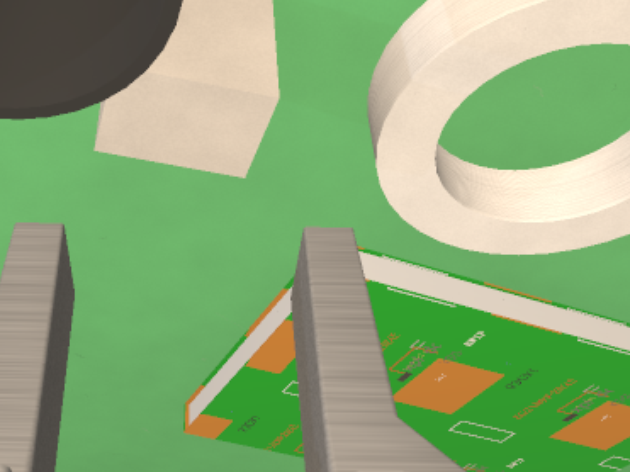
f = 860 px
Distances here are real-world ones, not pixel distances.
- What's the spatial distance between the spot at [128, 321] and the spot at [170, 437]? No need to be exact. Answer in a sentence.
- Measured in 3D, the distance from the spot at [128, 321] to the spot at [170, 437] is 12 centimetres.
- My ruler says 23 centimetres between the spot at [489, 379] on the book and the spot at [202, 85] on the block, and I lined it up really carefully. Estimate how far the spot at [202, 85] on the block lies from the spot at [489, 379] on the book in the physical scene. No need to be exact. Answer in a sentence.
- The direct distance between the spot at [489, 379] on the book and the spot at [202, 85] on the block works out to 23 centimetres.
